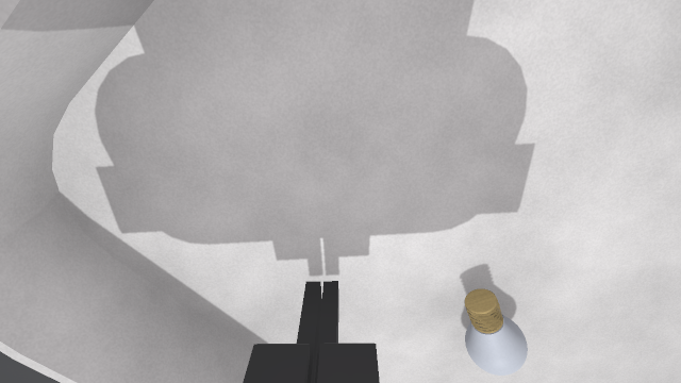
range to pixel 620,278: 13.9 cm
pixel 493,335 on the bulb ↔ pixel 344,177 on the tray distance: 8.2 cm
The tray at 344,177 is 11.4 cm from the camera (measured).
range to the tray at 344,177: 11.4 cm
